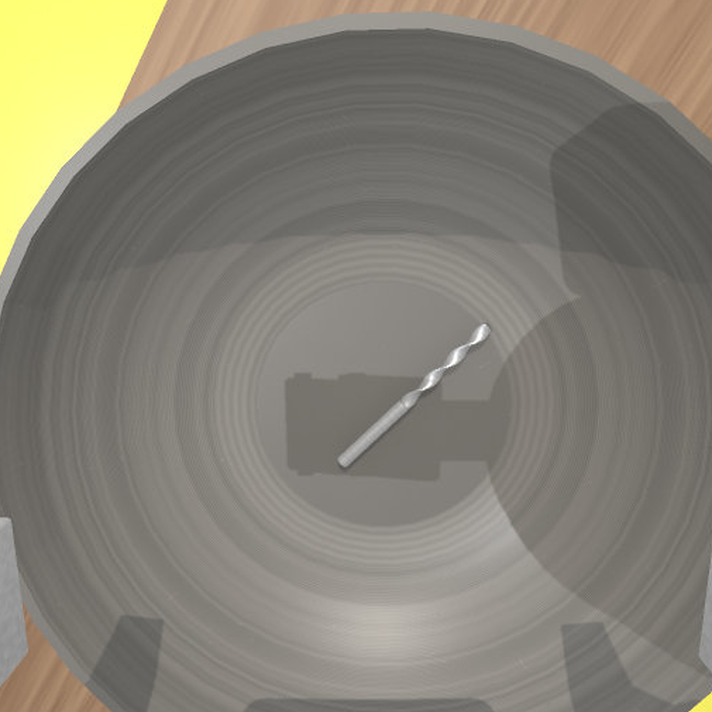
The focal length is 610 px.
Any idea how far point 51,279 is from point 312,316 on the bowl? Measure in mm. 71
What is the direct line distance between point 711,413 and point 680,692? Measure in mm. 68
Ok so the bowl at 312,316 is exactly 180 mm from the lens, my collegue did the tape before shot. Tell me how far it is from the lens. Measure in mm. 180
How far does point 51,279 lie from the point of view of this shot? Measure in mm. 139
